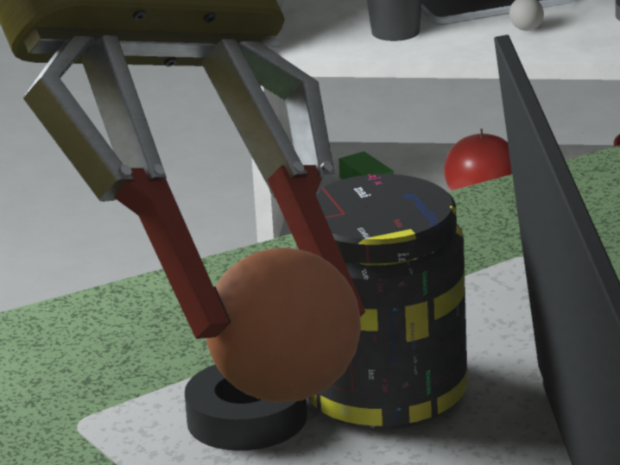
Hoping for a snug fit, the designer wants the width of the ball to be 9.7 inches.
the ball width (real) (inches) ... 1.9
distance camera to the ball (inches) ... 34.3
